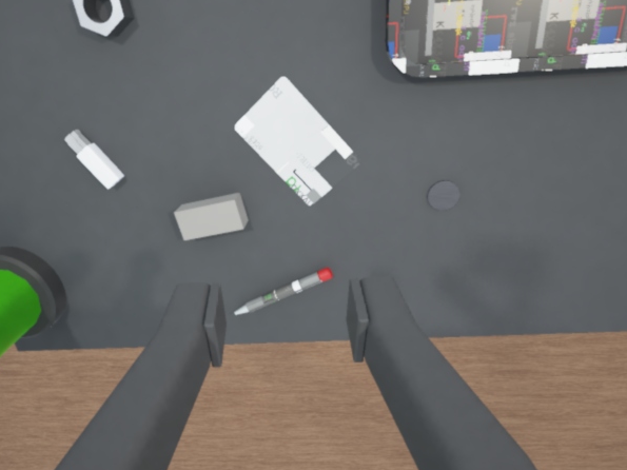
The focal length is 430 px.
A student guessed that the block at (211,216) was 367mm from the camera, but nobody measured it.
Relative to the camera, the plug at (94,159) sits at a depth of 332mm.
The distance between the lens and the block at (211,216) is 338mm.
